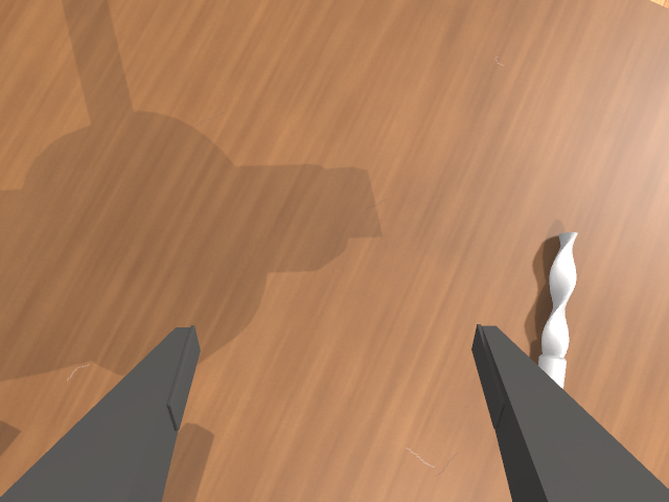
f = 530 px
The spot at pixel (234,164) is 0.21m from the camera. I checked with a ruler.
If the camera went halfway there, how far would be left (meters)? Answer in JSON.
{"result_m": 0.105}
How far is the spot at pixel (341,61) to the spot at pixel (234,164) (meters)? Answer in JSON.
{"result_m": 0.062}
